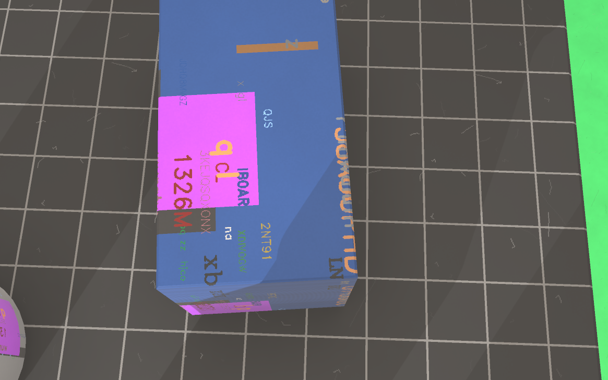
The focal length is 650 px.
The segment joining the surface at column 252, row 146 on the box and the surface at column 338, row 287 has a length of 2 in.
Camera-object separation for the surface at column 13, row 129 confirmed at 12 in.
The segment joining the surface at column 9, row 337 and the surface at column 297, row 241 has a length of 5 in.
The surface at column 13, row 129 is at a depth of 12 in.
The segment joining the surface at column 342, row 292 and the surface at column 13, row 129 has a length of 7 in.
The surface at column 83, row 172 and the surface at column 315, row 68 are 5 in apart.
